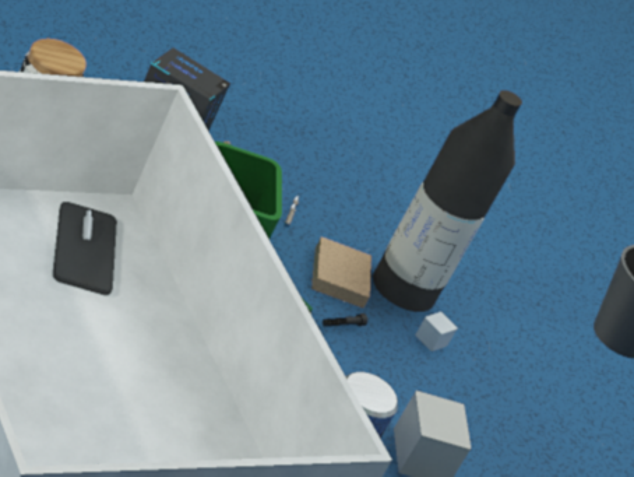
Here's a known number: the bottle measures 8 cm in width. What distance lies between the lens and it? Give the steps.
Physical span = 8.0 cm (as stated)
Edge pixels: (423, 181), (484, 216)
Span in the image = √((484 - 423)² + (216 - 181)²) = 70 px
Focal length ≈ 1880 px
Depth = focal length · physical span / span in the image = 1880 · 8.0 / 70 = 214.9 cm
